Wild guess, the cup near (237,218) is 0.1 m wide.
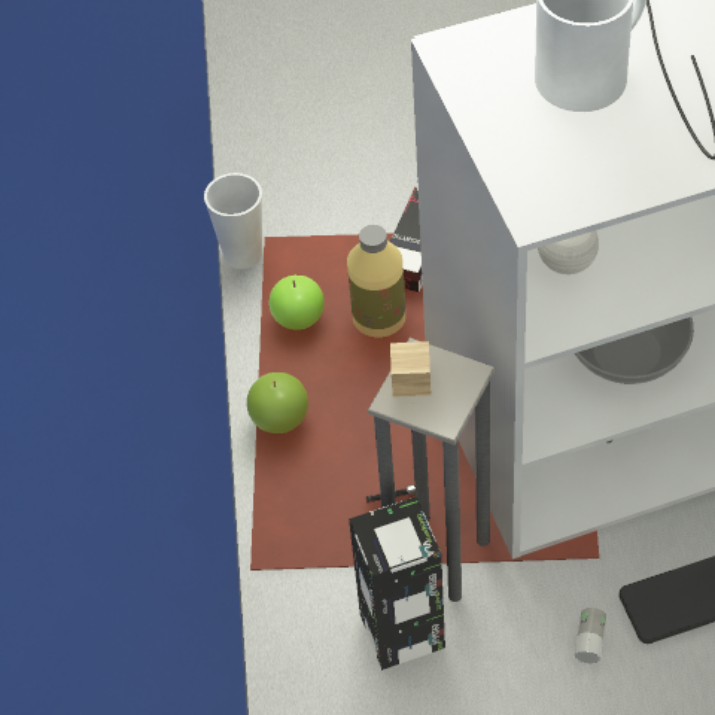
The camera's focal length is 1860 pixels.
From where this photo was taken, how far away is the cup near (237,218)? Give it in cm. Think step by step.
Physical size ≈ 5.6 cm
Edges: (212, 221), (261, 221)
Apparent size = 261 − 212 = 49 px
Depth = focal length × physical size ÷ apparent size = 1860 × 5.6 ÷ 49 = 212.6 cm
